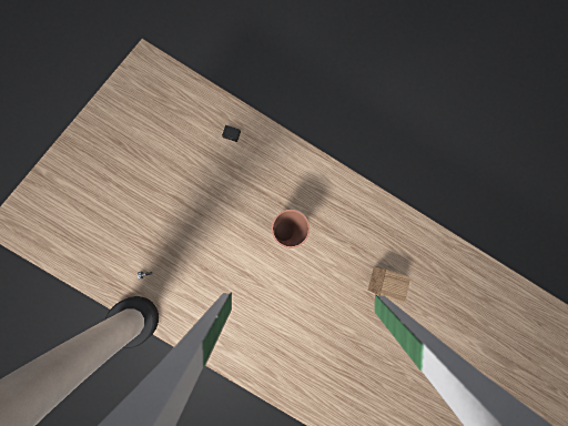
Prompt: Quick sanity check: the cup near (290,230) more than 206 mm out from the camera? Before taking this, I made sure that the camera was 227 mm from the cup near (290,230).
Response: Yes.

